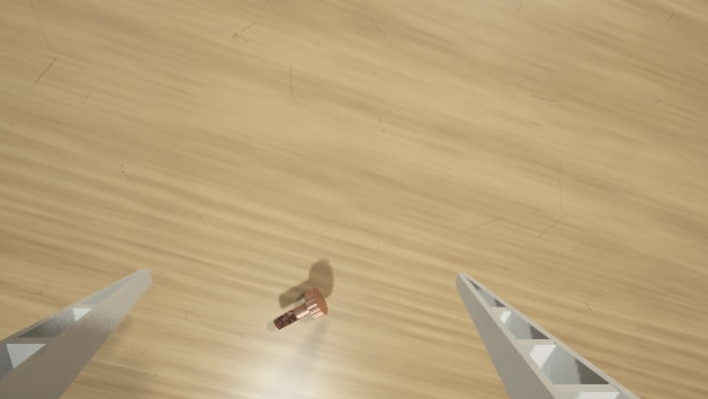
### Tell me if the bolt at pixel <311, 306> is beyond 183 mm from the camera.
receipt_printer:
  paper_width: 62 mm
yes

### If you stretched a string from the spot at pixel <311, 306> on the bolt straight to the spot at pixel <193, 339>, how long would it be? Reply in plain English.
Close to 94 mm.

